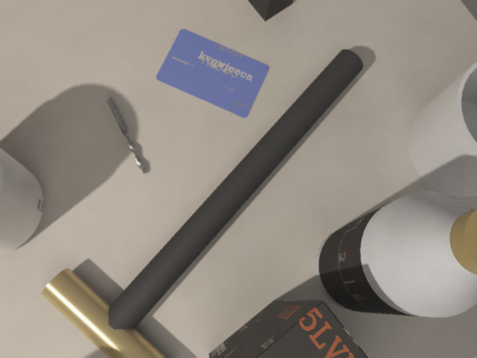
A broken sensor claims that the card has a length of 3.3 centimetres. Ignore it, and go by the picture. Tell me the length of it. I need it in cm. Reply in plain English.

About 8.5 centimetres.

